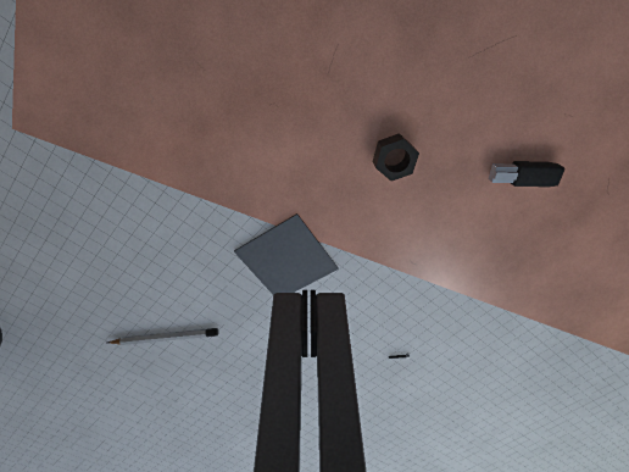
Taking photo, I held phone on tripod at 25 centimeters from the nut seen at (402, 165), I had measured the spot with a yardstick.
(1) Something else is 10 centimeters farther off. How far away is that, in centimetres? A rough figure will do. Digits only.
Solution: 35
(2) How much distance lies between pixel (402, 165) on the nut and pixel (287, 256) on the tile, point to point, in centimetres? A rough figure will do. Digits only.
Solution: 11
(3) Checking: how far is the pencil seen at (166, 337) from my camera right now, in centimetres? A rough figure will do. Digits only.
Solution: 33
